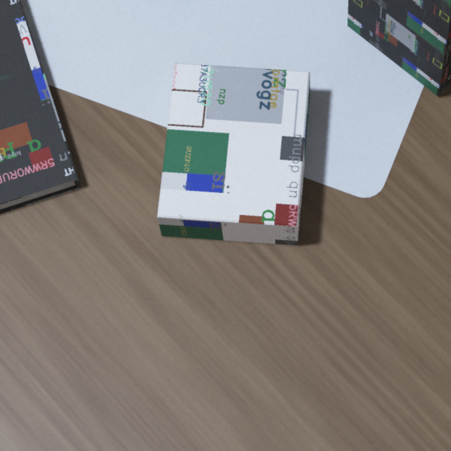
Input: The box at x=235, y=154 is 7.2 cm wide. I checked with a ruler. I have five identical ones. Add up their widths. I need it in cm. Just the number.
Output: 36
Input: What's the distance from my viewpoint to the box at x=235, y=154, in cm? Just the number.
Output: 92.4
